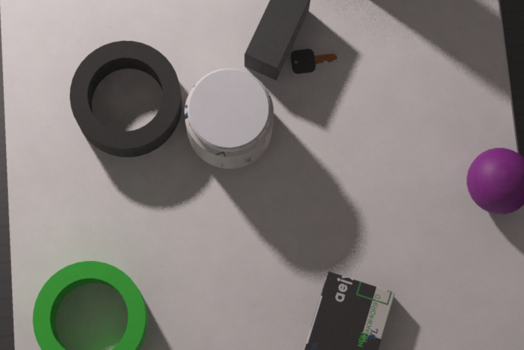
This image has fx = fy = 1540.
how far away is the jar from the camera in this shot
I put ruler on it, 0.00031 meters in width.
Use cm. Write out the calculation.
0.00031 meters can't be right, so I'll go by the picture.
Actual size ≈ 8.6 cm
Opposite edges: (184, 118), (273, 118)
Size in the image = 273 - 184 = 89 px
Distance = focal length * actual size / size in the image = 1540 * 8.6 / 89 = 148.8 cm
